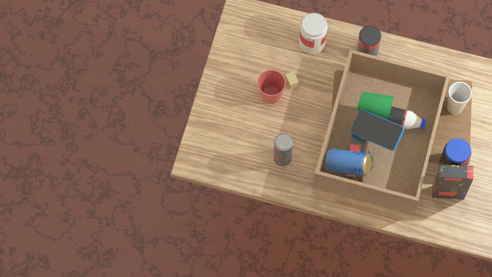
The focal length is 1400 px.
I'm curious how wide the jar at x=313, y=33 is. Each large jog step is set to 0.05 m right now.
0.08 m
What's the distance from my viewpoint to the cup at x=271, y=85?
4.17 m
